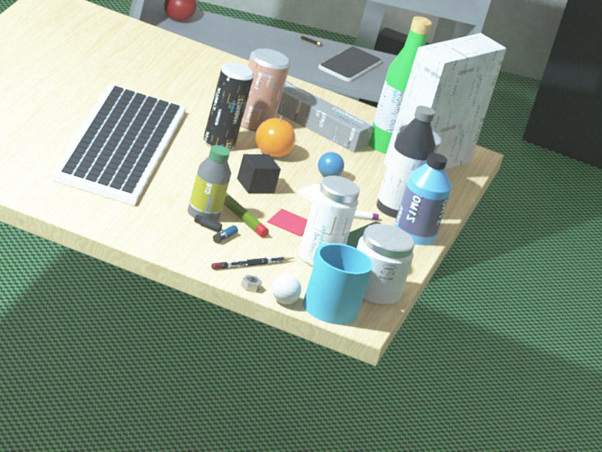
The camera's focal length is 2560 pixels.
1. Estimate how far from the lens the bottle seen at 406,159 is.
About 3.96 meters
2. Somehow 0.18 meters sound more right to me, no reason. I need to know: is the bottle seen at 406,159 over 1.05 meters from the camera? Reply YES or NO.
YES
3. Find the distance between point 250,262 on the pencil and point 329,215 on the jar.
About 0.14 meters
